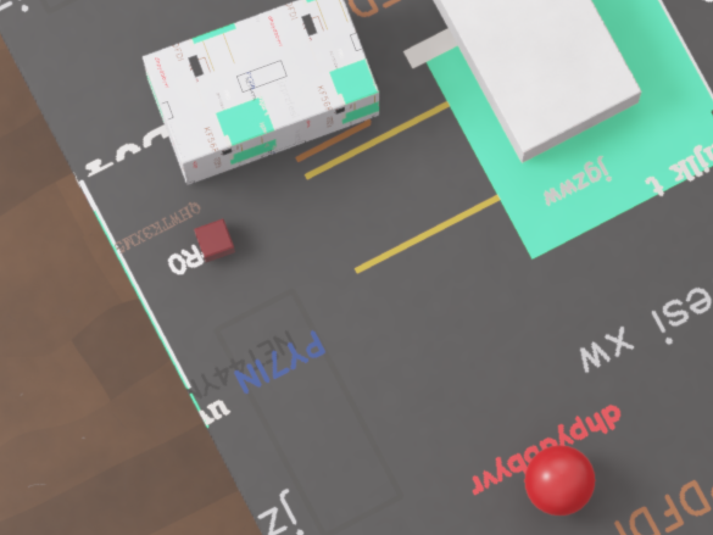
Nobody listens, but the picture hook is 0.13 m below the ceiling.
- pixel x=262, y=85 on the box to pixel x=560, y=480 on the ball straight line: 0.3 m
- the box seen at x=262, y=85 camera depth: 2.62 m
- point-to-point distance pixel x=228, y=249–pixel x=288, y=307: 0.05 m
